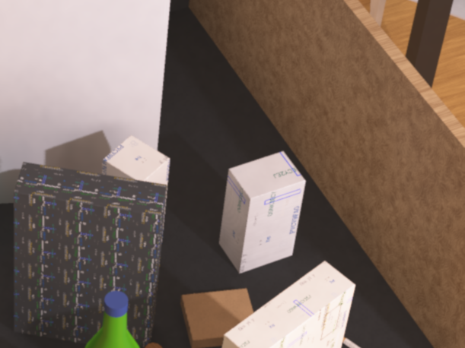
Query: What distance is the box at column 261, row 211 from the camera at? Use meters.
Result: Looks like 2.46 m.
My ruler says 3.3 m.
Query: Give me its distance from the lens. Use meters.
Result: It's 3.3 m, as stated.
